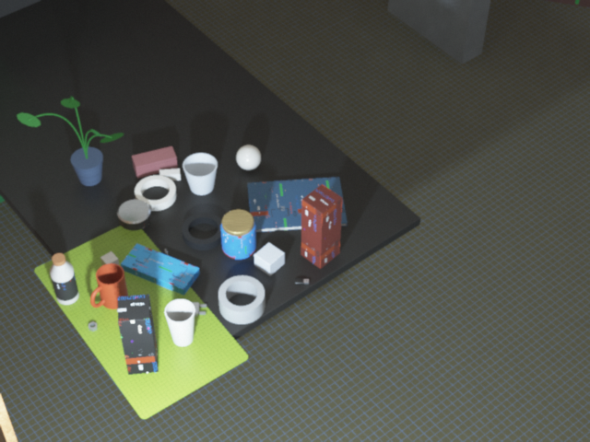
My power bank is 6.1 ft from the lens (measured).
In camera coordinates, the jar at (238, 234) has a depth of 8.6 ft.
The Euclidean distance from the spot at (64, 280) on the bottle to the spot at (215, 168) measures 1.7 ft.
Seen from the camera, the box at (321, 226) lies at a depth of 8.4 ft.
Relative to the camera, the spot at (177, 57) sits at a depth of 10.6 ft.
